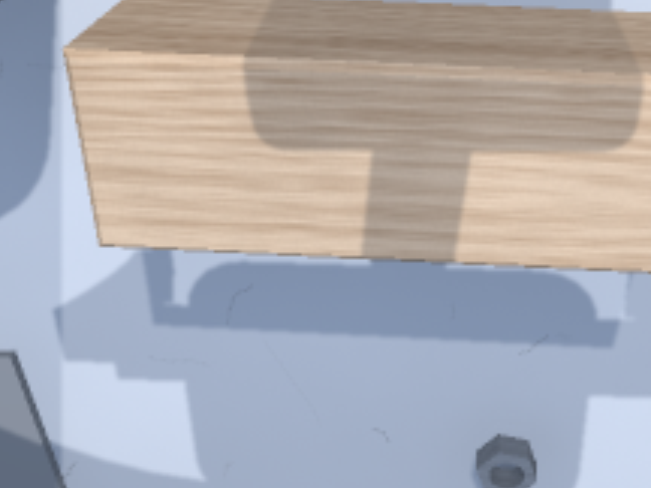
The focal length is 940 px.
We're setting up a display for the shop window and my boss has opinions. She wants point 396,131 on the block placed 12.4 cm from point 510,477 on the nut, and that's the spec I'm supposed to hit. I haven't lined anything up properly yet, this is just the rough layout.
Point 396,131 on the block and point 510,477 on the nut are 11.1 cm apart.
